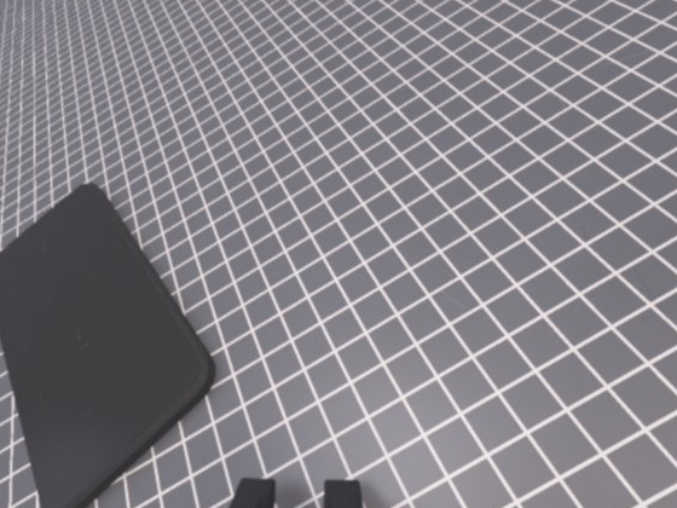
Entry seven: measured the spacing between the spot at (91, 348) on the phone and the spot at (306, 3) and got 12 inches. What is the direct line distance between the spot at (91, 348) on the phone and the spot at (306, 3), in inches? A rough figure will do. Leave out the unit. 12
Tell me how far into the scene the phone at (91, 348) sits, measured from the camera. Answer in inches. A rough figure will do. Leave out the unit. 9
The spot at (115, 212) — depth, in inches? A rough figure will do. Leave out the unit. 11
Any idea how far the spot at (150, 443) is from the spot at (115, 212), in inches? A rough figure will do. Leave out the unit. 6
